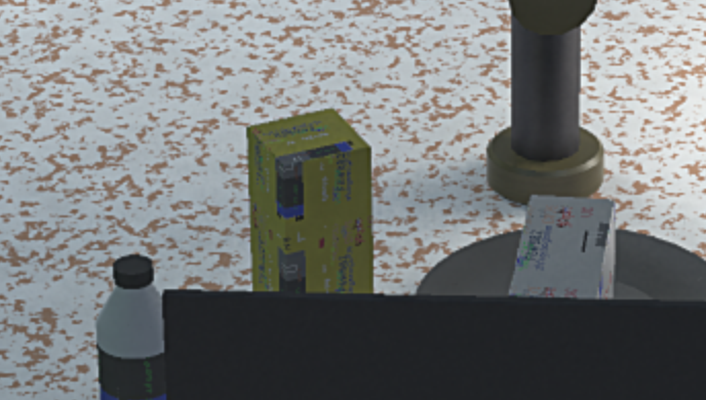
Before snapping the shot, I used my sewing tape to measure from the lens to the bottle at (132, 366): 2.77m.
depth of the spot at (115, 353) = 2.77m
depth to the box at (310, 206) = 2.82m
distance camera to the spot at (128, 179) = 3.21m
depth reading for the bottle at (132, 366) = 2.77m
